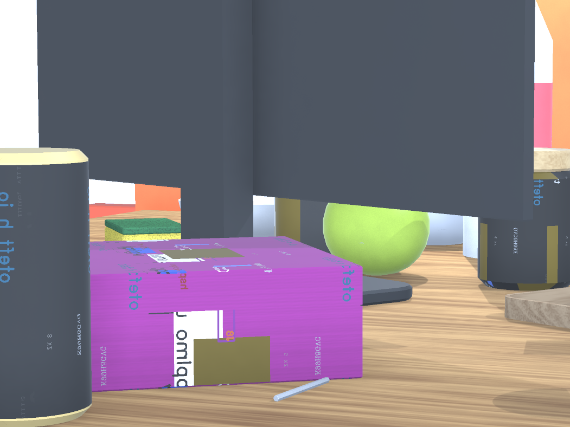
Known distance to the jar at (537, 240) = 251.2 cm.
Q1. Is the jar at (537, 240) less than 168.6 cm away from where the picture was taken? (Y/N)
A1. N

